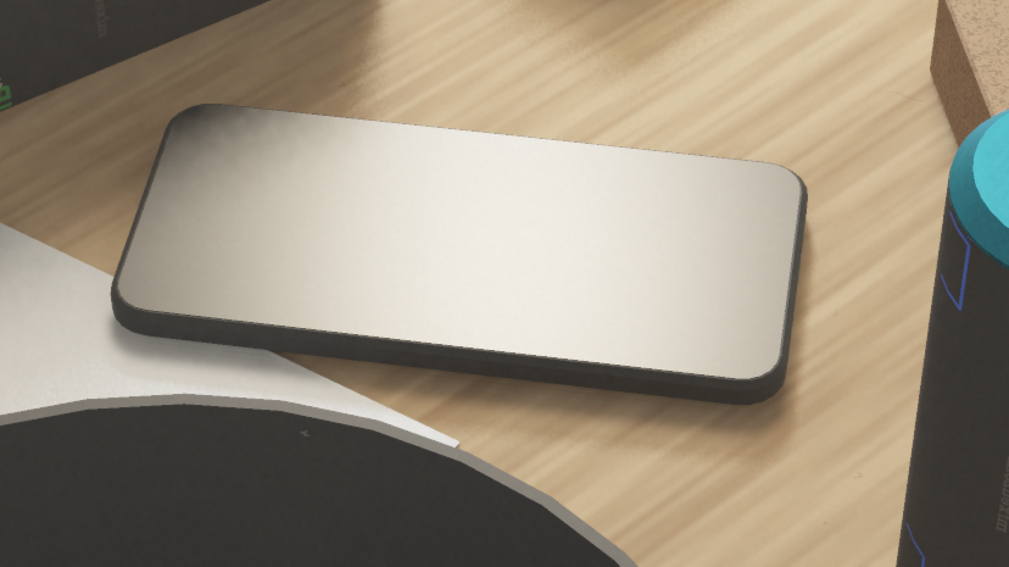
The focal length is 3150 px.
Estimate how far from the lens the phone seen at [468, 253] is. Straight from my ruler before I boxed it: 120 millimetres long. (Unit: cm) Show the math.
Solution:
Real span ≈ 12.0 cm (given)
Edge pixels: (137, 211), (796, 288)
Span in the image = √((796 - 137)² + (288 - 211)²) = 663 px
Depth = focal length · real span / span in the image = 3150 · 12.0 / 663 = 57.0 cm
